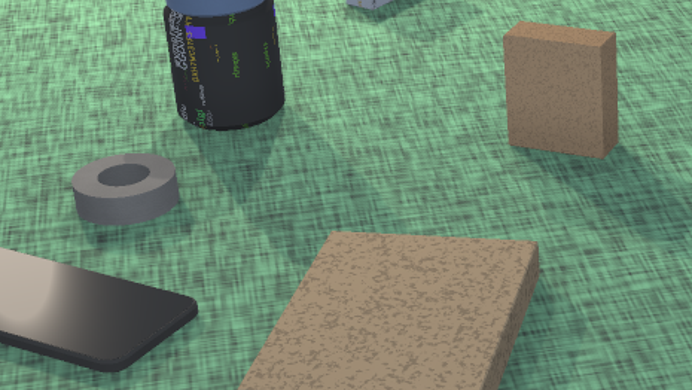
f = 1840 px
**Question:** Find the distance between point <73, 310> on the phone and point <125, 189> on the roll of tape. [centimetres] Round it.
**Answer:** 13 centimetres

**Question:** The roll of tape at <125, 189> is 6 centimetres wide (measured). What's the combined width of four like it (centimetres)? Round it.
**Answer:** 24 centimetres

